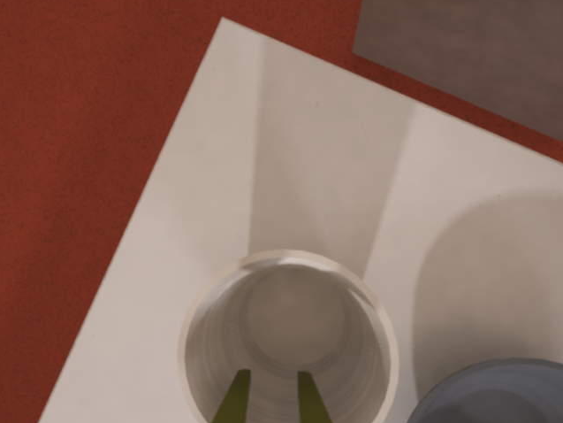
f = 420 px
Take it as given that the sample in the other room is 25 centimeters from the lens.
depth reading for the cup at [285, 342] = 23.2 centimeters
